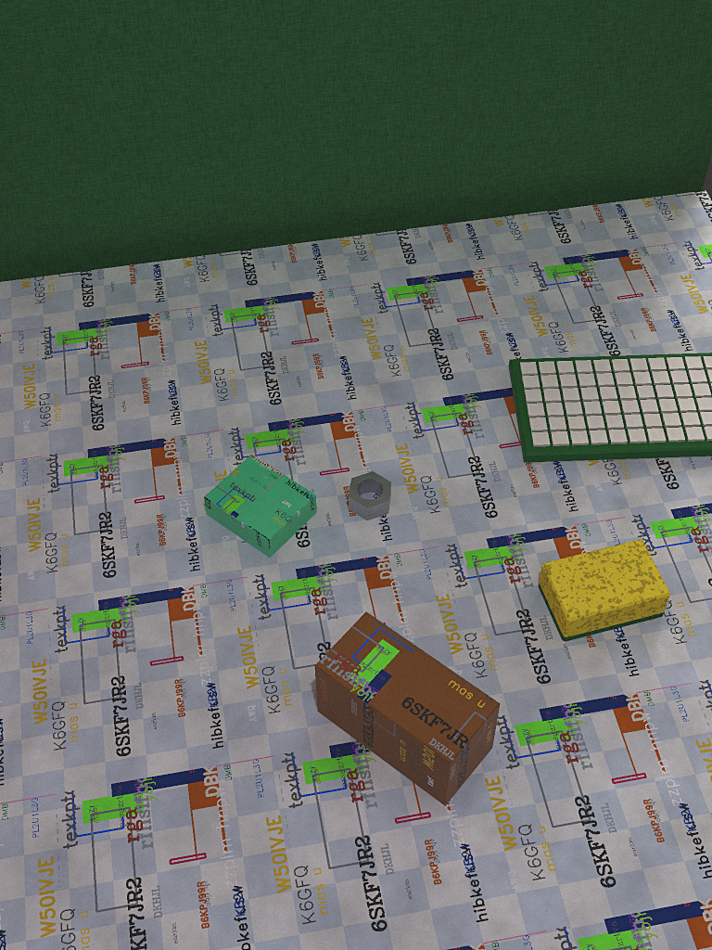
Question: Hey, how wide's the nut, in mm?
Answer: 39 millimeters.

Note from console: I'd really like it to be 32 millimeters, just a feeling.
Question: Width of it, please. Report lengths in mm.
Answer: 39 millimeters.

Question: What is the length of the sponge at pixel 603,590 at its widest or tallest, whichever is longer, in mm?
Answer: 102 millimeters.

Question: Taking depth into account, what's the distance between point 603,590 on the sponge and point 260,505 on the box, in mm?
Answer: 321 millimeters.

